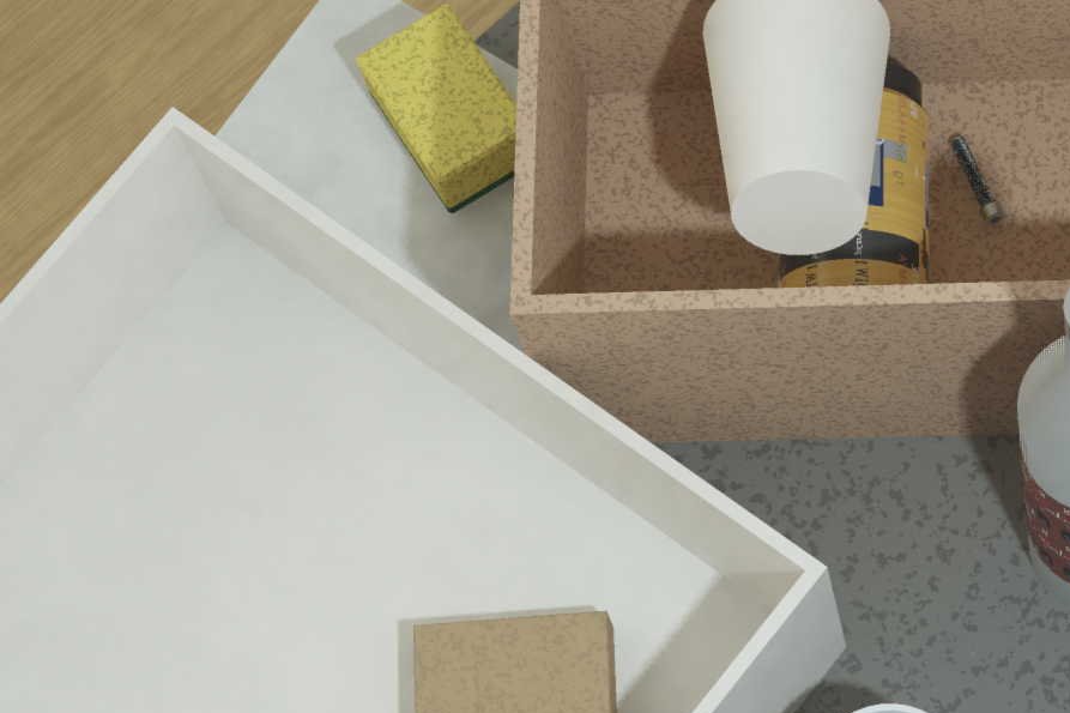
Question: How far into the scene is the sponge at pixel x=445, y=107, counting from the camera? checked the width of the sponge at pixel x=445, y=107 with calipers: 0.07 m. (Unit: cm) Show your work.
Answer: Real size = 7.0 cm (given)
Opposite edges: (400, 139), (496, 76)
Apparent size = sqrt((496 - 400)**2 + (139 - 76)**2) = 115 px
Focal length ~ 4000 px
Distance = focal length * real size / apparent size = 4000 * 7.0 / 115 = 243.5 cm
